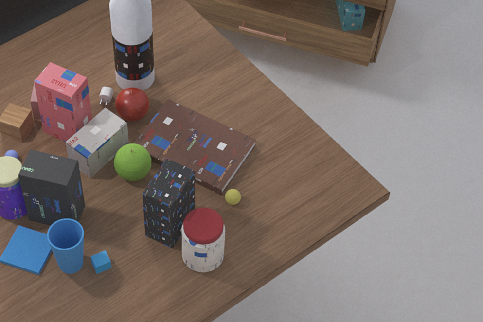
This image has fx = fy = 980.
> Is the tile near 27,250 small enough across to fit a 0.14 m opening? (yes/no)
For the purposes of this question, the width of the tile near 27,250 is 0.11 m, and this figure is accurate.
Yes.
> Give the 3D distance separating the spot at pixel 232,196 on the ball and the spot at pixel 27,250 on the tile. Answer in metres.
0.54 m.
